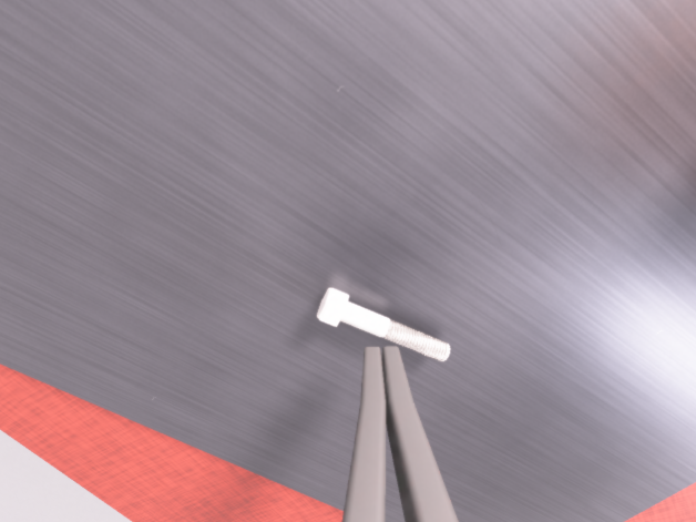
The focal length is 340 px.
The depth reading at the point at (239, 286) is 13 cm.
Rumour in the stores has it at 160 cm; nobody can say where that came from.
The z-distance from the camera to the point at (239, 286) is 13 cm.
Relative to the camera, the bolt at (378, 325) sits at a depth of 13 cm.
